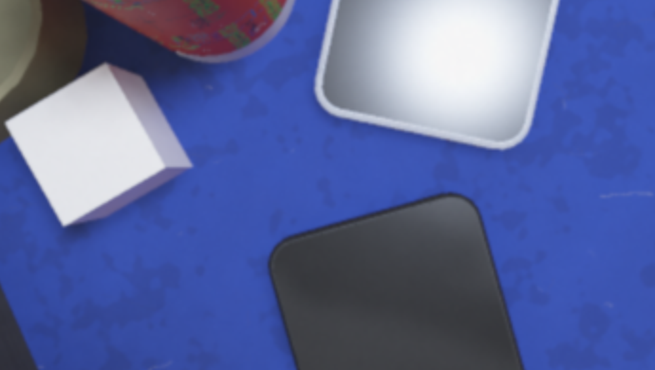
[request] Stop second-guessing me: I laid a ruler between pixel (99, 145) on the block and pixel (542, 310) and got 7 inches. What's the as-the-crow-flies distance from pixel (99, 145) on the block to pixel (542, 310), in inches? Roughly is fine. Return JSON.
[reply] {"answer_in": 7}
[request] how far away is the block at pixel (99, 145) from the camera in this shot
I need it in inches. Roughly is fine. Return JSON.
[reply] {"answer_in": 10}
